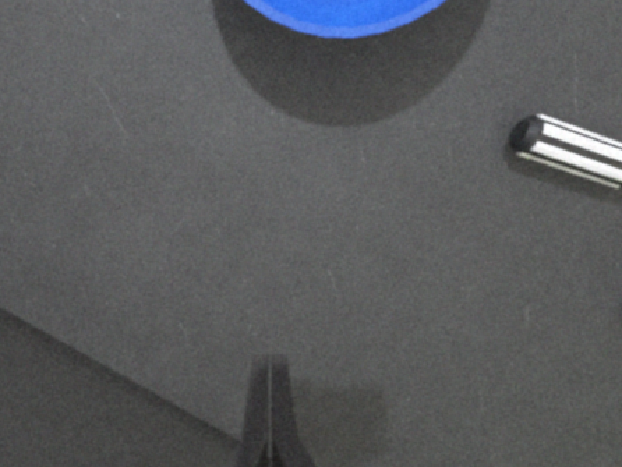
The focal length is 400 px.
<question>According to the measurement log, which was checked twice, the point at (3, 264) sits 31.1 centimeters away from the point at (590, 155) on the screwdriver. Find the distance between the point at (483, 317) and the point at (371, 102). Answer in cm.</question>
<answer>approx. 15.4 centimeters</answer>
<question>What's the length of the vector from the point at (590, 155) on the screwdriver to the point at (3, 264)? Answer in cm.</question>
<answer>31.1 centimeters</answer>
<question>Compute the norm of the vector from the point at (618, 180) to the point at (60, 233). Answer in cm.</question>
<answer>approx. 28.6 centimeters</answer>
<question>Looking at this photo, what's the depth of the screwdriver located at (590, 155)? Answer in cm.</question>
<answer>approx. 20 centimeters</answer>
